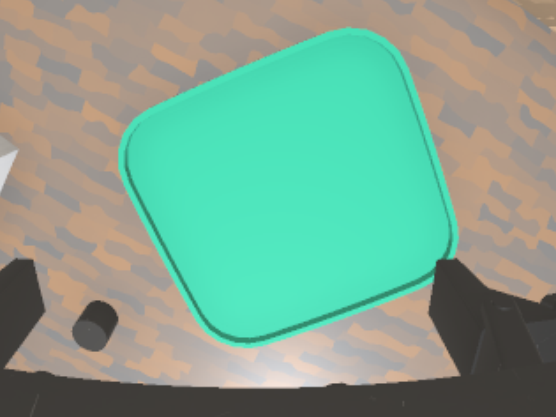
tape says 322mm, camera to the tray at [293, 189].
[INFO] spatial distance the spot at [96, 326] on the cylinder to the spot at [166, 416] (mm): 329
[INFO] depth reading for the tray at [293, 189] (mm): 322
